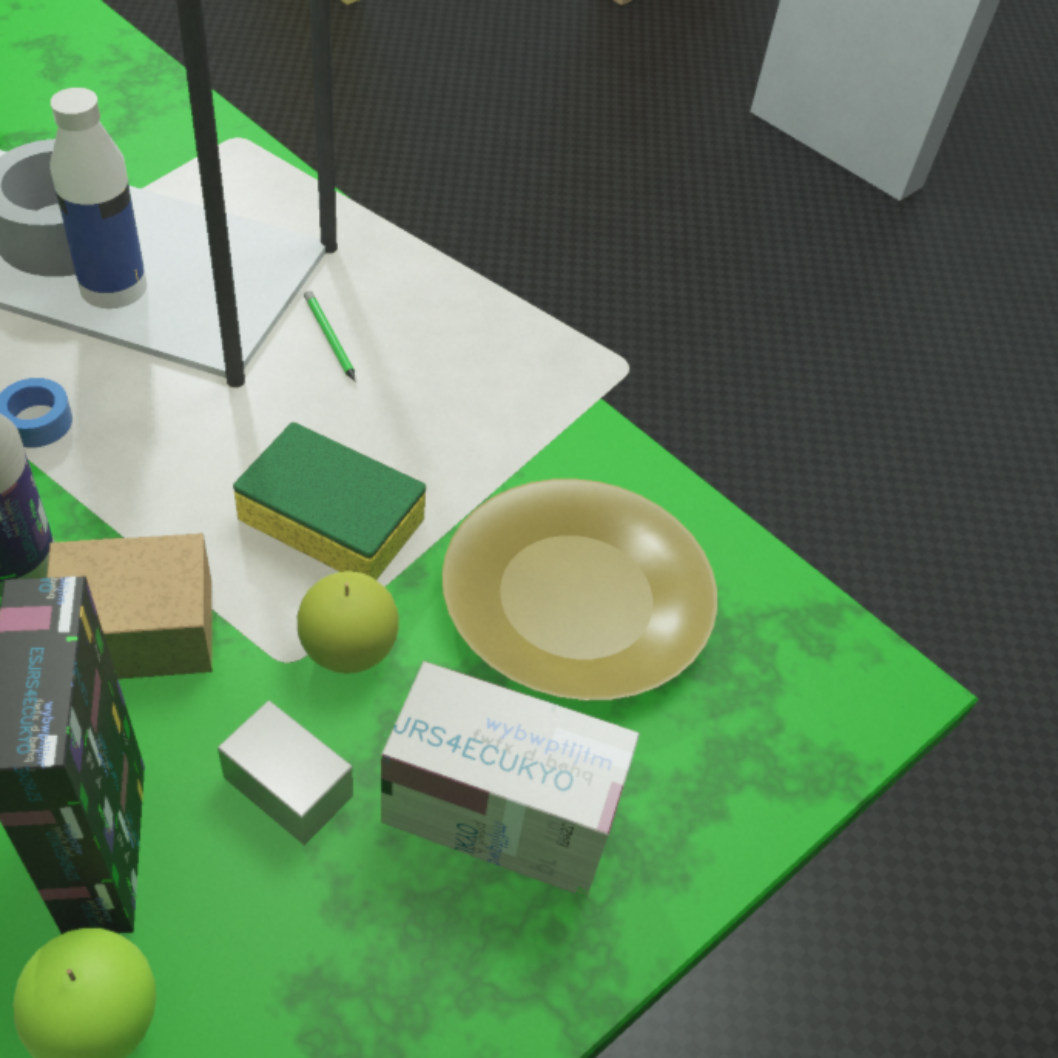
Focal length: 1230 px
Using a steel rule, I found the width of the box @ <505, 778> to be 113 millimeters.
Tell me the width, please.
113 millimeters.

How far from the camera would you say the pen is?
876 millimeters.

